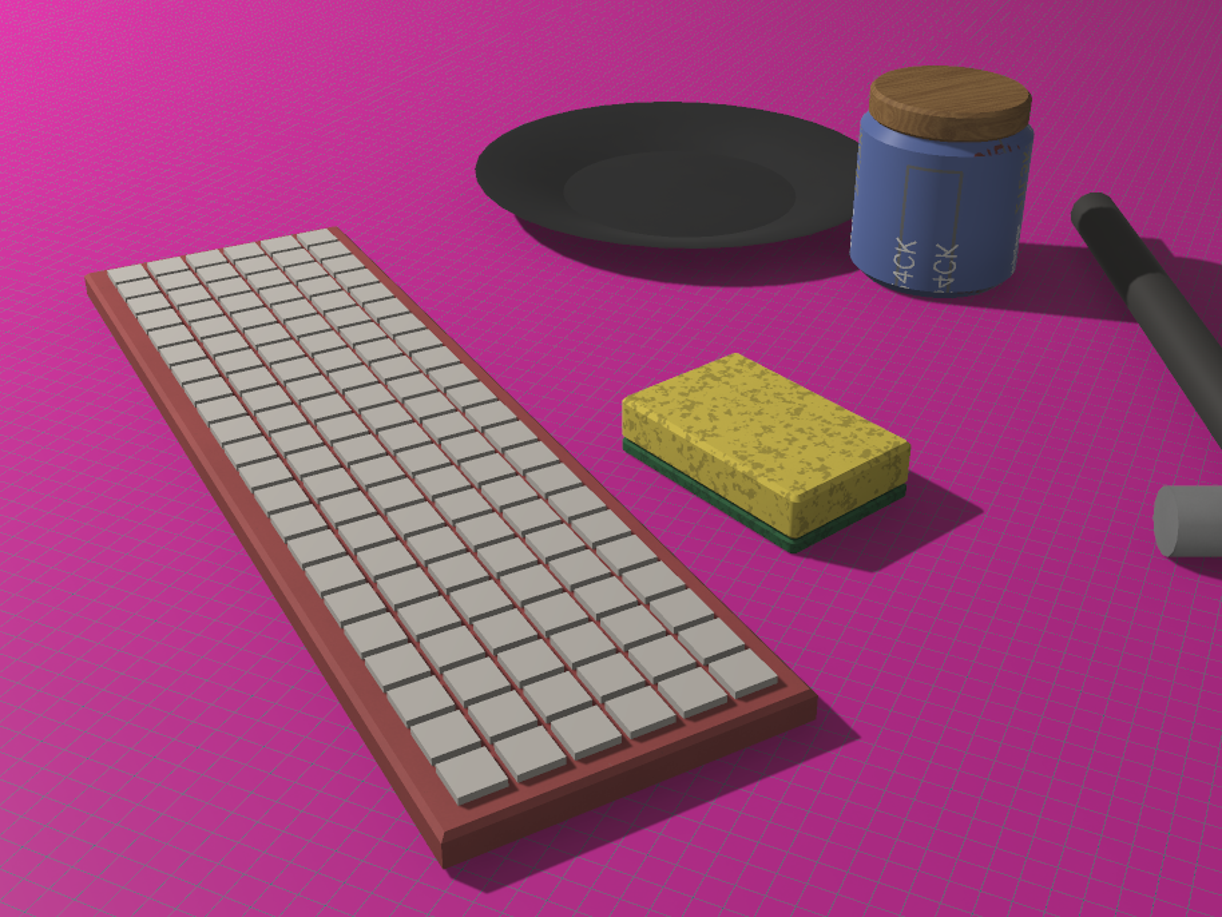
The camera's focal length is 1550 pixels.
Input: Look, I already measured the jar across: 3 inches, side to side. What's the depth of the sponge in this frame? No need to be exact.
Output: 21 inches
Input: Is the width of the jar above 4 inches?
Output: No
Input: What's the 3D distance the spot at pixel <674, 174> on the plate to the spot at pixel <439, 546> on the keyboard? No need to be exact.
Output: 15 inches
